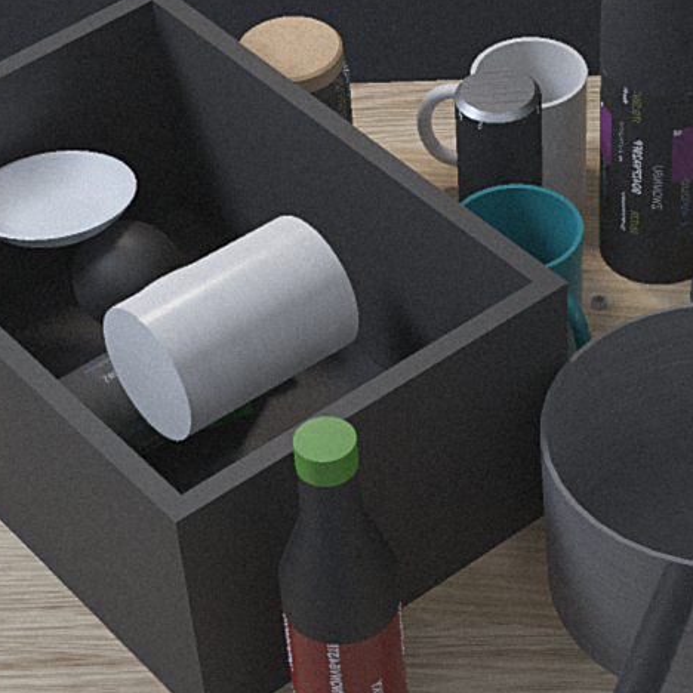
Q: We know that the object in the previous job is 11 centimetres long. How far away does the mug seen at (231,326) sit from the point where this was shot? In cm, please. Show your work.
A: Actual span ≈ 7.7 cm
Edges: (196, 263), (268, 389)
Span in the image = √((268 − 196)² + (389 − 263)²) = 145 px
Focal length ≈ 2490 px
Depth = focal length × actual span ÷ span in the image = 2490 × 7.7 ÷ 145 = 132.2 cm
